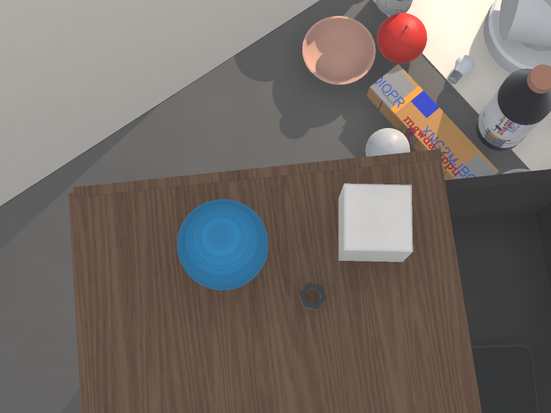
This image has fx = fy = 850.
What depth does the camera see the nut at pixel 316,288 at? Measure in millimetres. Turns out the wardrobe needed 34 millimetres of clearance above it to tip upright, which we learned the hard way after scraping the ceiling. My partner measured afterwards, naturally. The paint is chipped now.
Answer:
558
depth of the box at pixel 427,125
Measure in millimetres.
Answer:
1096
